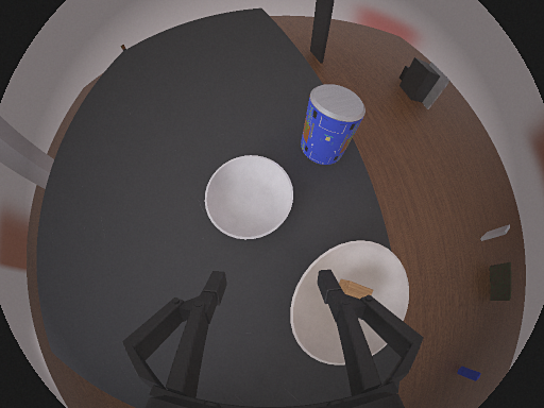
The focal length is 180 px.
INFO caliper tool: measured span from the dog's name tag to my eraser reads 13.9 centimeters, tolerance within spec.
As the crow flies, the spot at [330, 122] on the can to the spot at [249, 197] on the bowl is 15.2 centimeters.
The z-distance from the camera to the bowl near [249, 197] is 26.2 centimeters.
